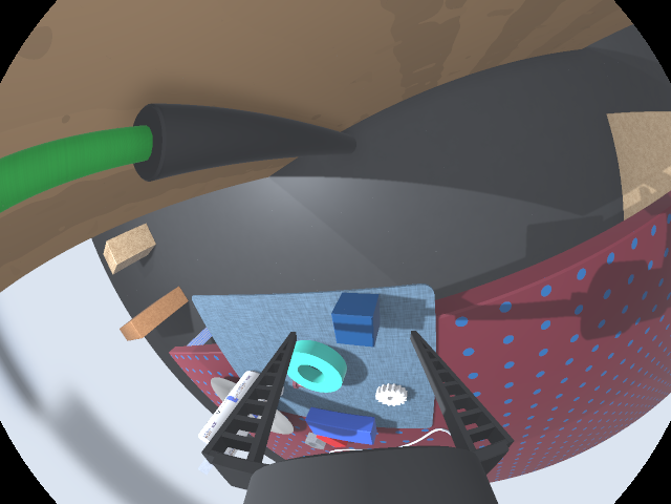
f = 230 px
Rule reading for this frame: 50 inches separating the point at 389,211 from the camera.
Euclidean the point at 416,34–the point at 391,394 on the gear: 29.6 inches
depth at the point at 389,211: 50 inches
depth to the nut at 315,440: 17.2 inches
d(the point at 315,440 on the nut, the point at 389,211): 44.6 inches
